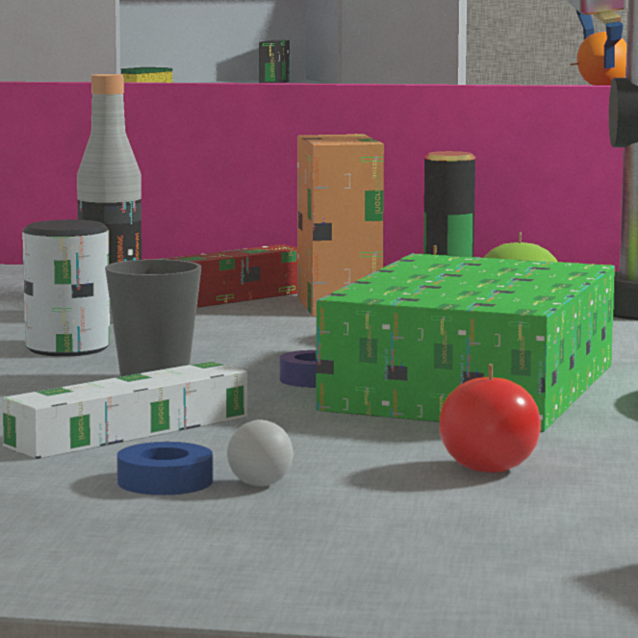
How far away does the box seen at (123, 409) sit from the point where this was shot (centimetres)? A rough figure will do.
133 centimeters

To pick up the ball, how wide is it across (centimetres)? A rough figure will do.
4 centimeters

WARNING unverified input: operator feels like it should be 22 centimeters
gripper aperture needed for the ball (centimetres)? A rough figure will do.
4 centimeters

